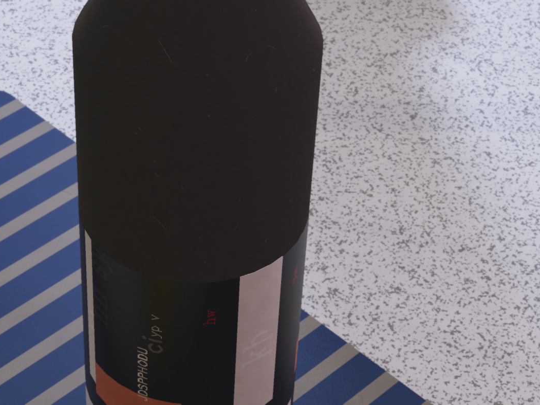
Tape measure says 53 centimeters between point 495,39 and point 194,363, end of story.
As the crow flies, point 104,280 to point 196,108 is 12.9 centimeters.
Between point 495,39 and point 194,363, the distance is 53 centimeters.
